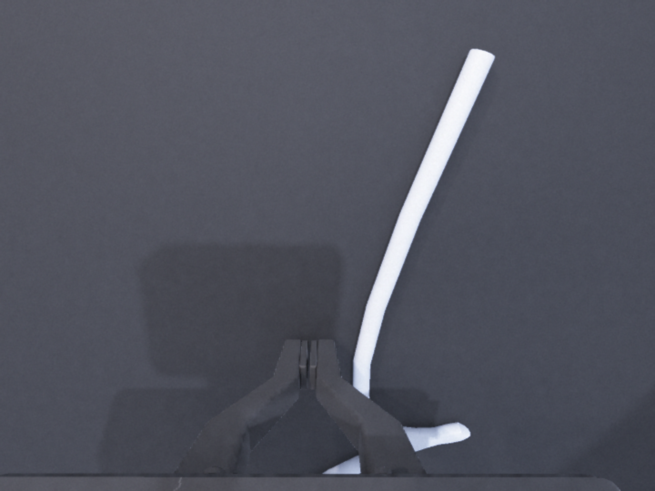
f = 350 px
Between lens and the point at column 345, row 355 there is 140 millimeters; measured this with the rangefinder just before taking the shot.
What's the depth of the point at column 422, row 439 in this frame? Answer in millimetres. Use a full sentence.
Measured from the camera, the point at column 422, row 439 is 153 millimeters away.
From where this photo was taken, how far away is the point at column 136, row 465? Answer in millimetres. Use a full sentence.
The distance from the camera to the point at column 136, row 465 is 164 millimeters.
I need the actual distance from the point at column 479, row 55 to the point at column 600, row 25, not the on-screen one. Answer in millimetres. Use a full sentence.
Measured in 3D, the distance from the point at column 479, row 55 to the point at column 600, row 25 is 36 millimeters.
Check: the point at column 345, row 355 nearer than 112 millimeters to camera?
no
